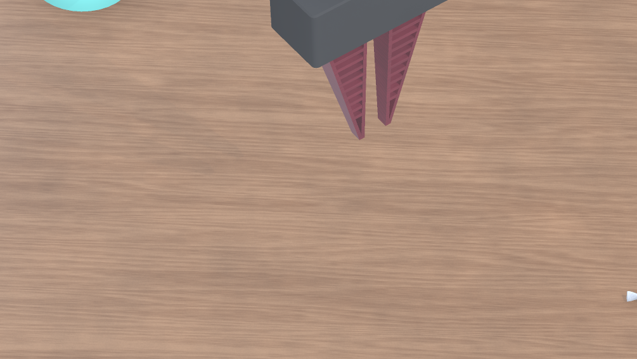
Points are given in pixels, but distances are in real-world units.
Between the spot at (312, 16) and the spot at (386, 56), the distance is 0.11m.
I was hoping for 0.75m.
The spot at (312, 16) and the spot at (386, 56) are 0.11m apart.
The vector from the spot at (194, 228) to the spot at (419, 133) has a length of 0.18m.
